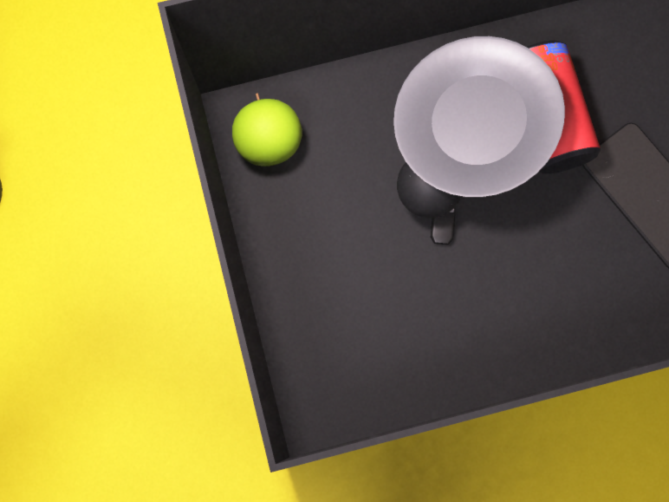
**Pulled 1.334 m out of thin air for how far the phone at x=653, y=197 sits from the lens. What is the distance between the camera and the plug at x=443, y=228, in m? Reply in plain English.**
Around 1.002 m.

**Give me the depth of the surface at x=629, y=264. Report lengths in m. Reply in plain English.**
That's 1.005 m.

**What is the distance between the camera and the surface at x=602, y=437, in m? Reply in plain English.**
0.977 m from the camera.

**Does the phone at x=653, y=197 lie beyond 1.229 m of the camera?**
No

